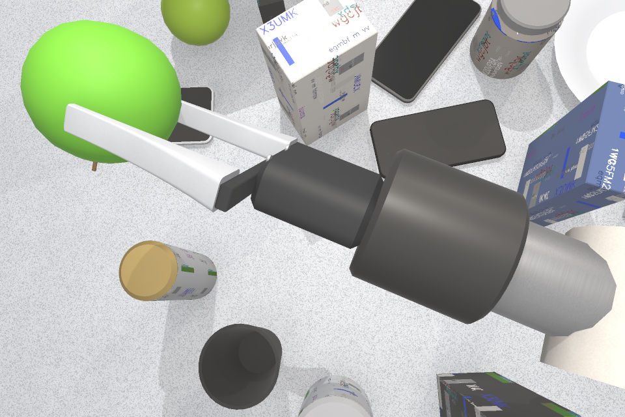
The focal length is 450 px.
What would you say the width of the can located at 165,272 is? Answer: 5 centimeters.
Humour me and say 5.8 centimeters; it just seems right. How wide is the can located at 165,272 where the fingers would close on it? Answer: 5 centimeters.
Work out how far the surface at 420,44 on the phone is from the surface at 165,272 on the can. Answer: 40 centimeters.
